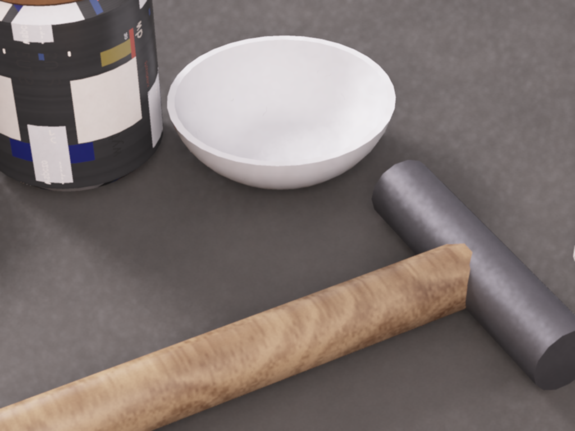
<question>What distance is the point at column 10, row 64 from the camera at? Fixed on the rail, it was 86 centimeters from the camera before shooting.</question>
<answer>86 centimeters</answer>
